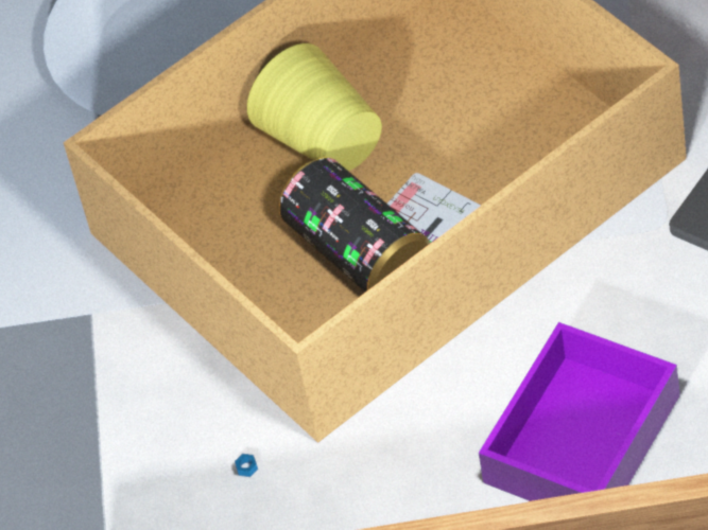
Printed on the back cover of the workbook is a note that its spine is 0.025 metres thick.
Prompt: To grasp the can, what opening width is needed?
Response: 0.07 metres

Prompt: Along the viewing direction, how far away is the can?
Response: 2.69 metres

